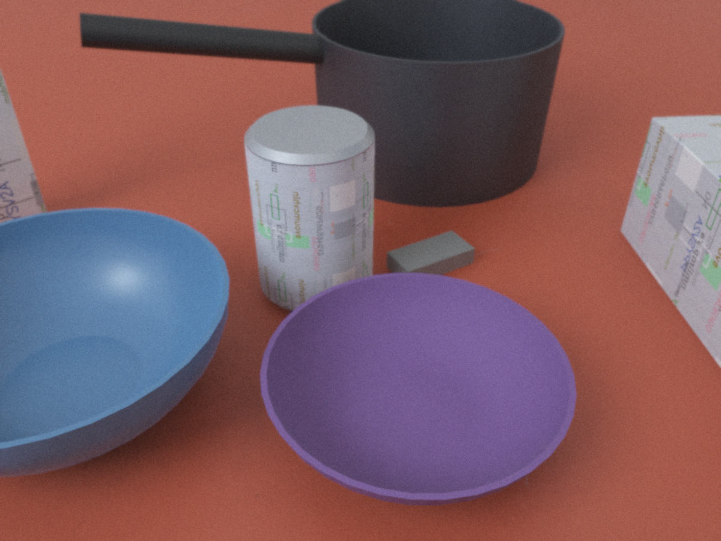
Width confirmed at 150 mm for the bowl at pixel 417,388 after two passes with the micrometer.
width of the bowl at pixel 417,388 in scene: 150 mm
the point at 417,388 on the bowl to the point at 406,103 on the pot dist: 219 mm
